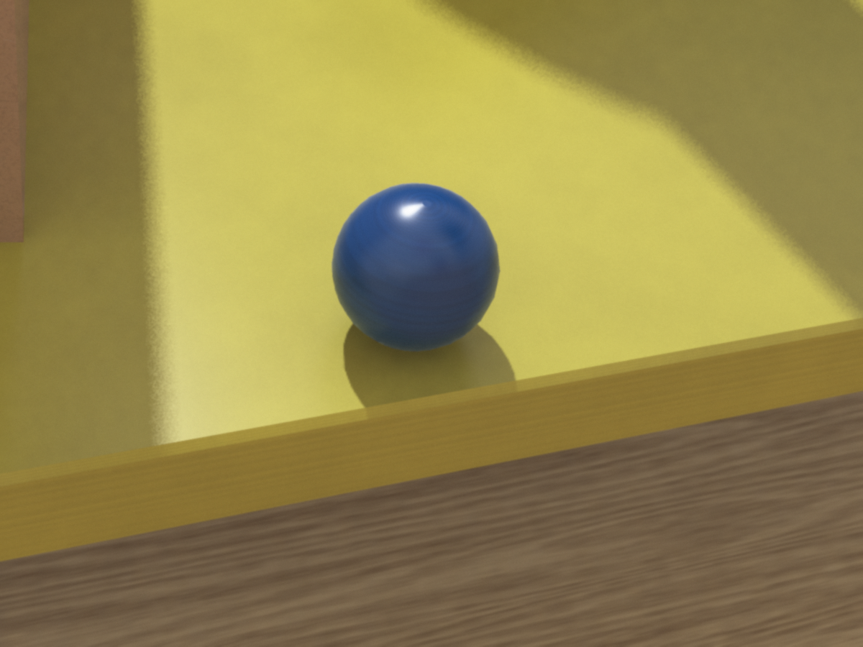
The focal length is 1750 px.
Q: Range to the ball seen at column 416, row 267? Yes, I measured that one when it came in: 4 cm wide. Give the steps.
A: Physical span: about 4.0 cm (given)
Opposite edges: (341, 304), (489, 230)
Apparent span = sqrt((489 - 341)^2 + (304 - 230)^2) = 165 px
Distance from the camera = focal length * physical span / apparent span = 1750 * 4.0 / 165 = 42.4 cm
